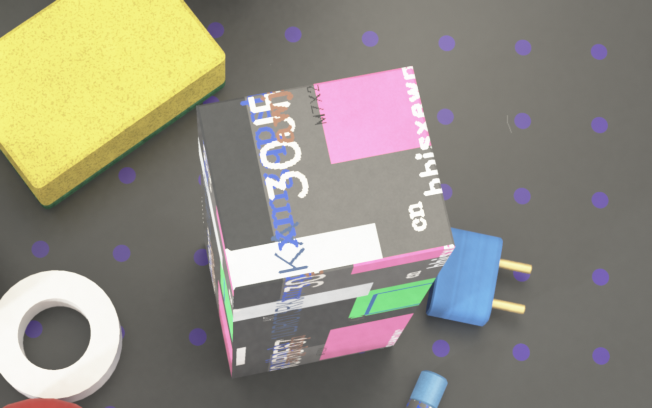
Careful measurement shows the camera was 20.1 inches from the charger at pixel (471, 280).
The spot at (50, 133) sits 19.7 inches from the camera.
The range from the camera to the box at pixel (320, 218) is 14.8 inches.
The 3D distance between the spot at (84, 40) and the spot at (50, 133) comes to 1.3 inches.
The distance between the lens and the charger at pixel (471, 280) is 20.1 inches.
